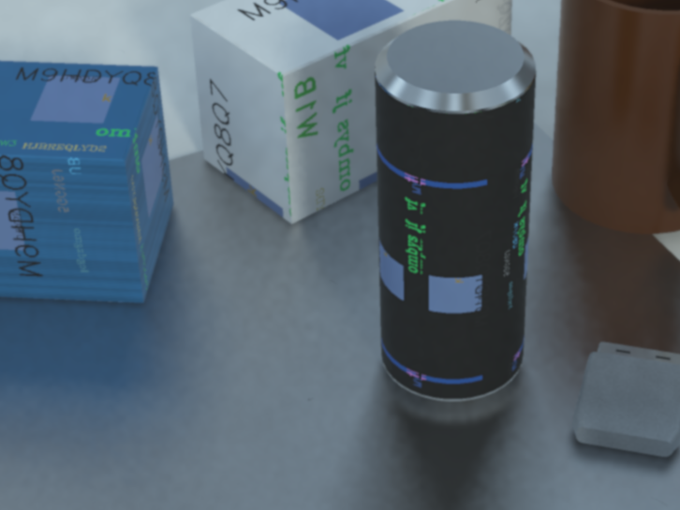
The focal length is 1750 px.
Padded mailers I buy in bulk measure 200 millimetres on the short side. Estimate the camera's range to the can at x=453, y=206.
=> 576 millimetres
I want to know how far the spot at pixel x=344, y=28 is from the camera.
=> 702 millimetres
